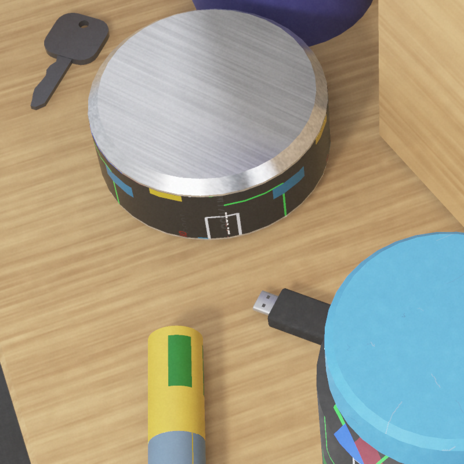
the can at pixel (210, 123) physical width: 8 cm.
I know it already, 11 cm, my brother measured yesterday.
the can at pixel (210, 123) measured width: 11 cm.
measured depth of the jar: 48 cm.
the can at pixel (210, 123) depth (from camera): 71 cm.
